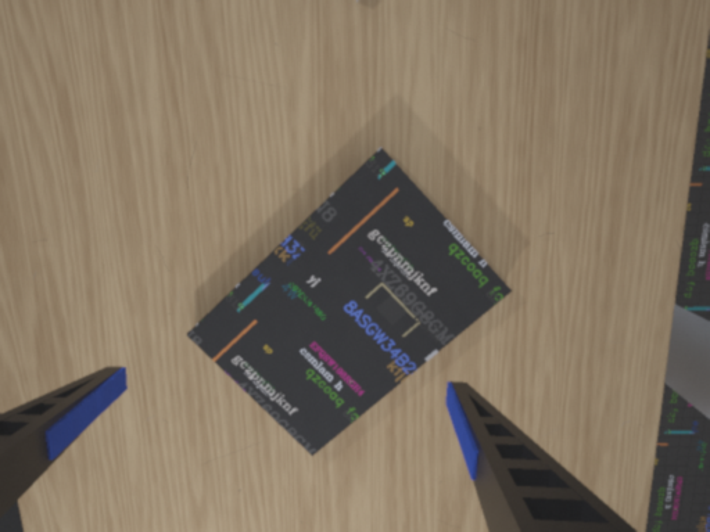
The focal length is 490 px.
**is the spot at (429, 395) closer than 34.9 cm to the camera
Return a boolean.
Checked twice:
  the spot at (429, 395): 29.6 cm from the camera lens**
True.

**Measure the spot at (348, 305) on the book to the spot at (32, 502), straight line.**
~26.1 cm.

